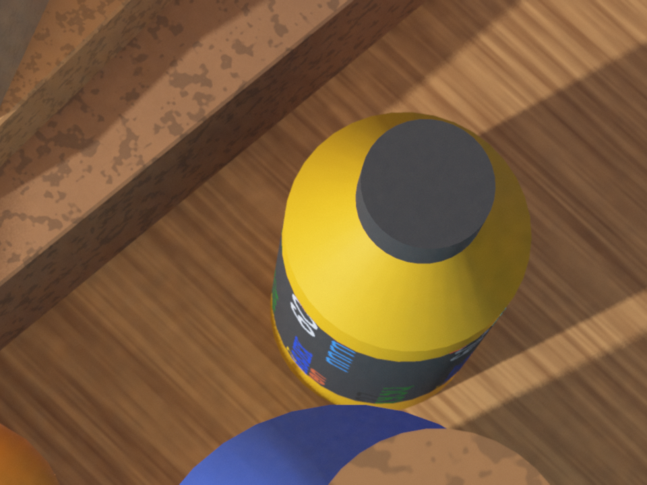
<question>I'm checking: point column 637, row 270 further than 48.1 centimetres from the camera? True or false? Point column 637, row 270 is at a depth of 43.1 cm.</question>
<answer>false</answer>
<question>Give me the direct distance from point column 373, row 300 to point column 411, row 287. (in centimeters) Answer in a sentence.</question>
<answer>A straight line from point column 373, row 300 to point column 411, row 287 would be 0.8 centimetres long.</answer>
